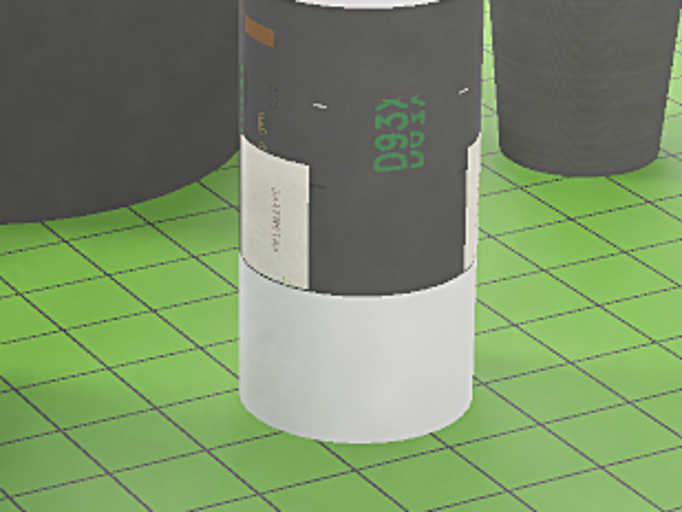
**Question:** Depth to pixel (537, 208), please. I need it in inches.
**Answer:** 40.6 inches.

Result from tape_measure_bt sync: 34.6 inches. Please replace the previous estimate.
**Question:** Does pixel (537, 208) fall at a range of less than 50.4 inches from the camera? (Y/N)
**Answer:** Y.

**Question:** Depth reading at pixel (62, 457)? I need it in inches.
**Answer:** 29.5 inches.

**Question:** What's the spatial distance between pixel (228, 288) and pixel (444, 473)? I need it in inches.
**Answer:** 4.2 inches.

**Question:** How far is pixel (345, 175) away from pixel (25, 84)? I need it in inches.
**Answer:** 5.6 inches.

